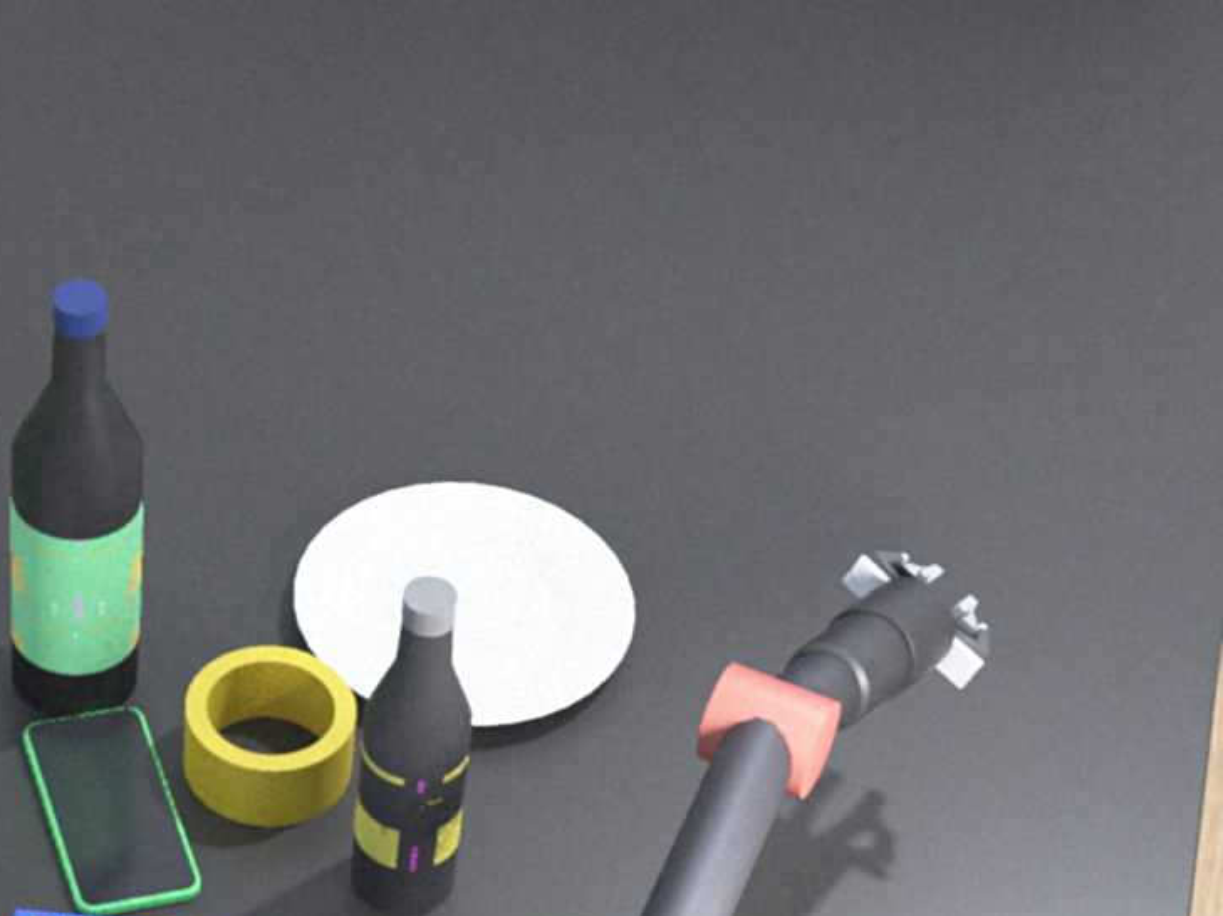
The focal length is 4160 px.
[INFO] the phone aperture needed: 0.07m.
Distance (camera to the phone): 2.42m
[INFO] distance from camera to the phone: 2.42m.
